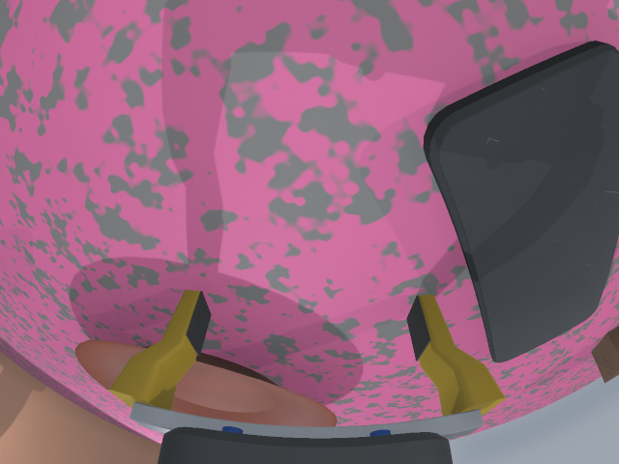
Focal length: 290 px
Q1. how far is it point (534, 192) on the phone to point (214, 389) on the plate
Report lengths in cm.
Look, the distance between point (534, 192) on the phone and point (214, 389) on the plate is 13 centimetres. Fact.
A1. 13

